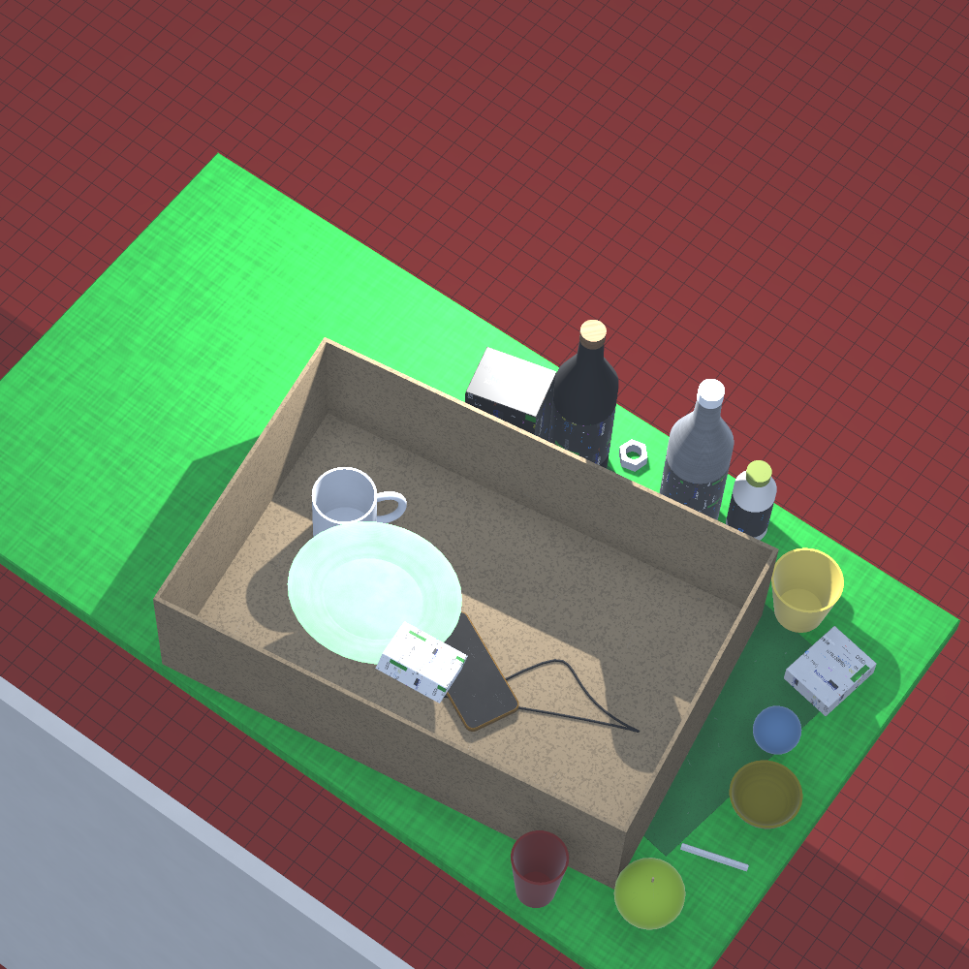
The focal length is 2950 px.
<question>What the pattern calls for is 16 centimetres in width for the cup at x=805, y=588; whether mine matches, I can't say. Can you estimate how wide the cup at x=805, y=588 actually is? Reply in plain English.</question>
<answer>Something like 9 centimetres.</answer>
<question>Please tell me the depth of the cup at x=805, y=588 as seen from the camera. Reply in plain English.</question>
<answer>About 356 centimetres.</answer>
